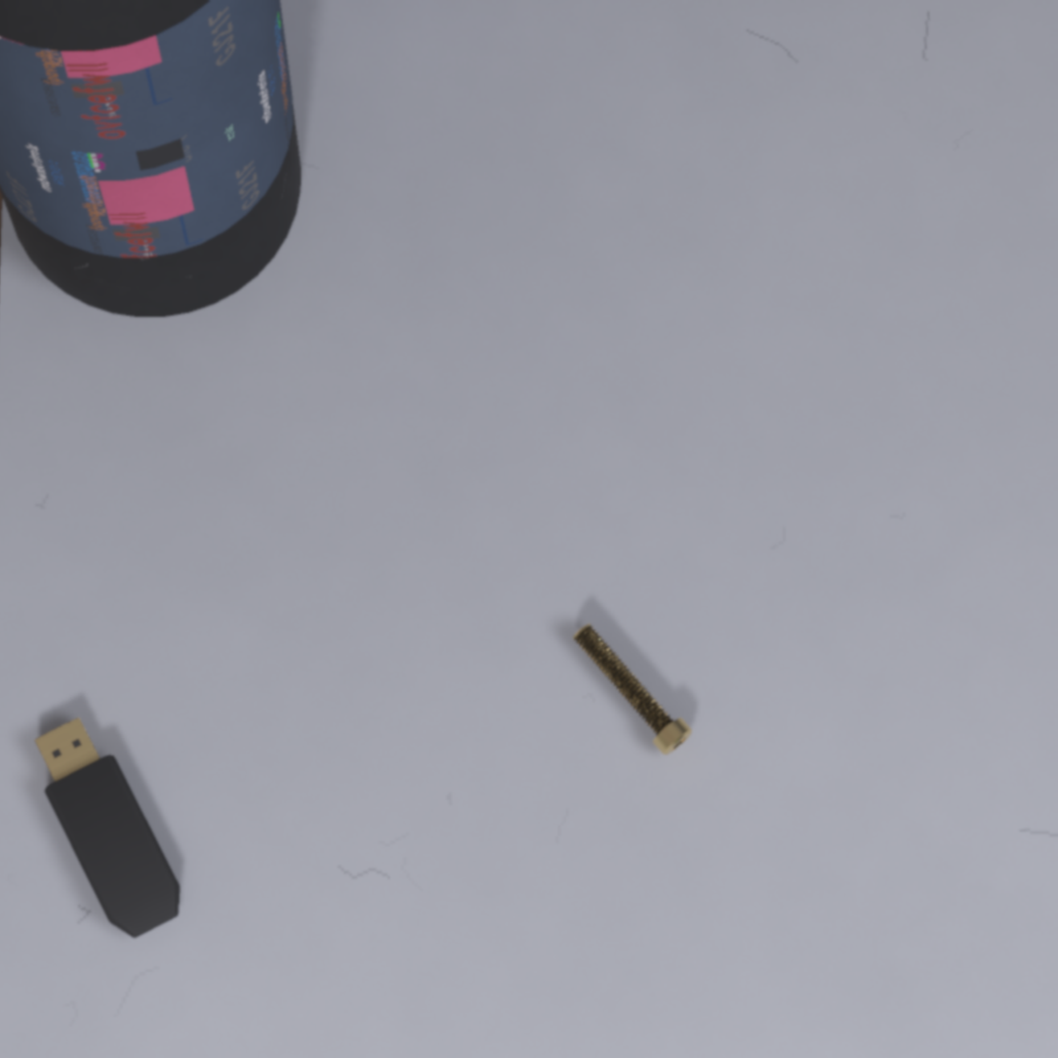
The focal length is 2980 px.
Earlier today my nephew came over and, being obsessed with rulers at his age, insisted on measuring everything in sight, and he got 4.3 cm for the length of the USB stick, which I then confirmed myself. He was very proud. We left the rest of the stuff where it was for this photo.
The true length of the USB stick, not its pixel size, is 4.3 cm.
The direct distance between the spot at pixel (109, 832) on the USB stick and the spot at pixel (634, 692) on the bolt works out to 10.4 cm.
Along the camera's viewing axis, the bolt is 57.9 cm out.
